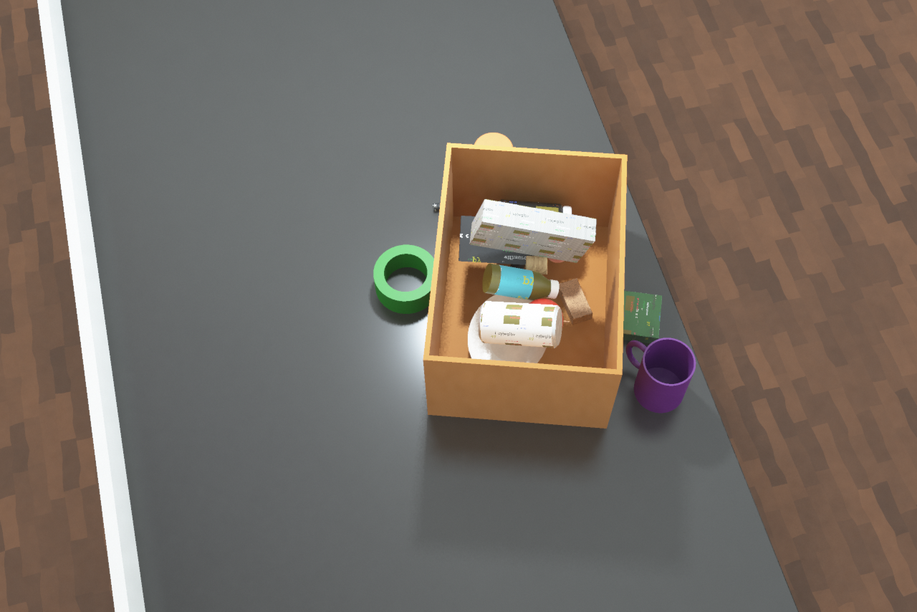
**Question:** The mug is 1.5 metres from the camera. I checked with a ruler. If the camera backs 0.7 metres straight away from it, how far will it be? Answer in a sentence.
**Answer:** That comes to 2.2 metres.

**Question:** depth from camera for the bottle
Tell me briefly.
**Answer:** 1.4 metres from the camera.

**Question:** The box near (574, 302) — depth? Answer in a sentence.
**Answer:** The camera is 1.53 metres from the box near (574, 302).

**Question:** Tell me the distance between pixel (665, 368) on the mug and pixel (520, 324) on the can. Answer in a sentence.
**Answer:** I get 0.26 metres.

